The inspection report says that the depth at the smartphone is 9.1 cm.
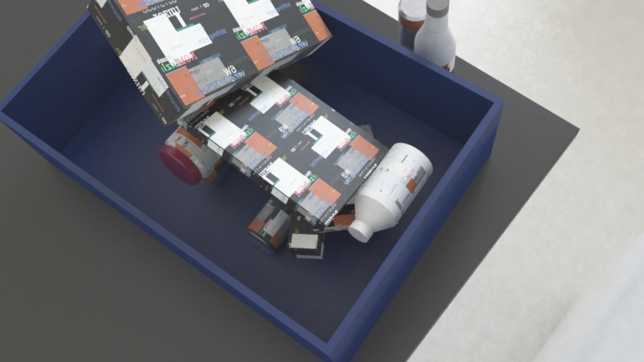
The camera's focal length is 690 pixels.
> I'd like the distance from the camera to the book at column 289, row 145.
Close to 89.8 cm.
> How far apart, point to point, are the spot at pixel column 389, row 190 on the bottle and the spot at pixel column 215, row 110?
My estimate is 24.8 cm.
